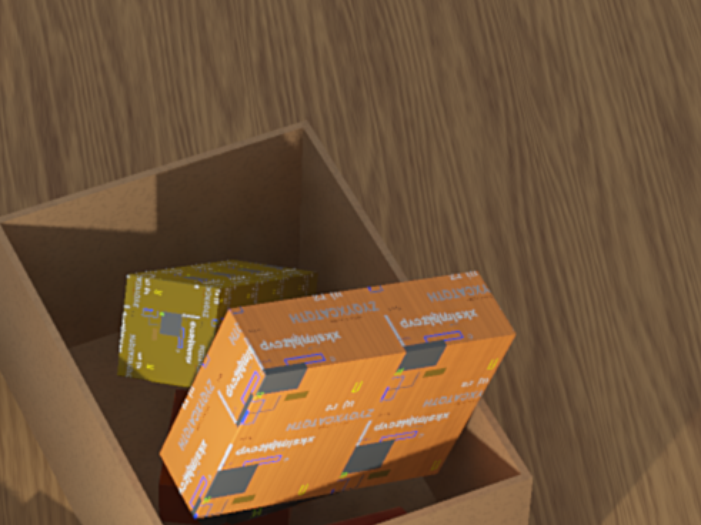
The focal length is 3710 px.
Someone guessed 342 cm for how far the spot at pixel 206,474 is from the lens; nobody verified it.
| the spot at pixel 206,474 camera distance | 257 cm. |
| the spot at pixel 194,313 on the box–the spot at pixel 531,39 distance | 58 cm. |
